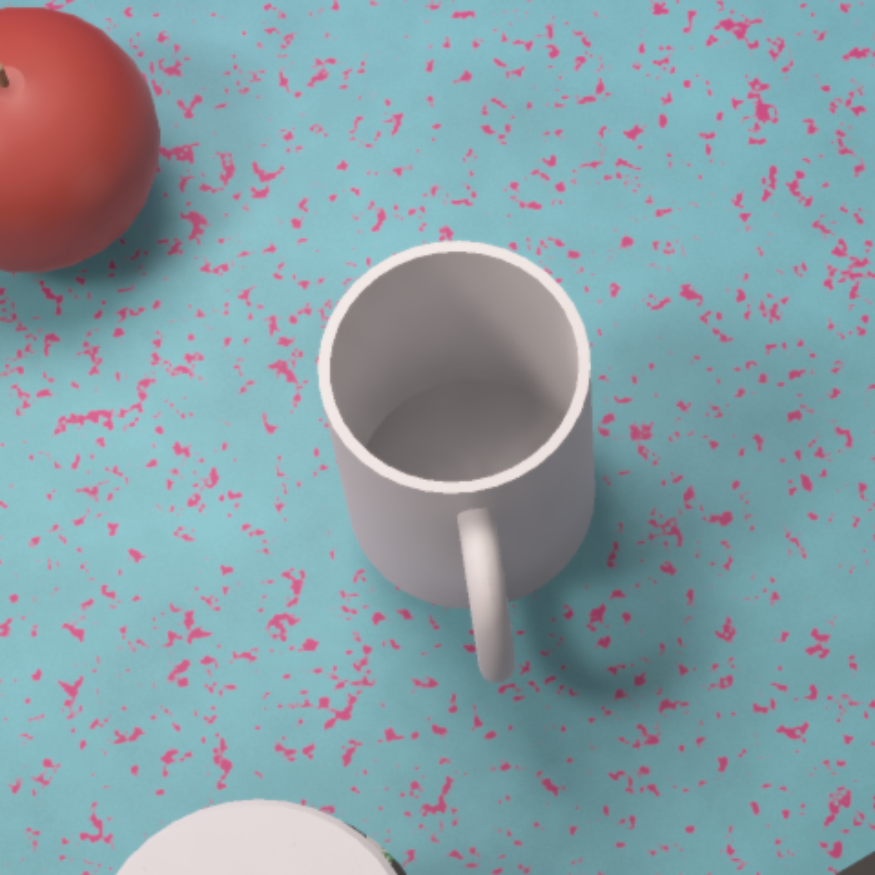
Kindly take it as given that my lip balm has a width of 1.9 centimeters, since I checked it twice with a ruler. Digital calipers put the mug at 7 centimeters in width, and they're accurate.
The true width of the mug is 7 centimeters.
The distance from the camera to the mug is 99.9 centimeters.
